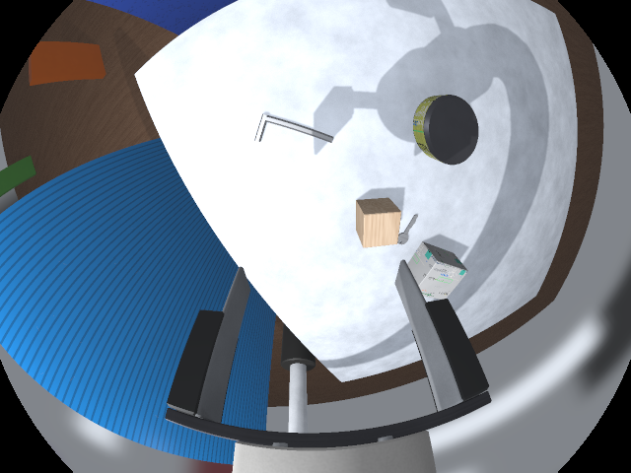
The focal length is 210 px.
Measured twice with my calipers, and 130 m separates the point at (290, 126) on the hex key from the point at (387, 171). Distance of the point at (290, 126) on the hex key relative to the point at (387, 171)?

About 129 mm, going by the photo. Is 130 m a typo?

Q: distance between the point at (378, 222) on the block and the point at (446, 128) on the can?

about 136 mm

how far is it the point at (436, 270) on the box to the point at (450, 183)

about 125 mm

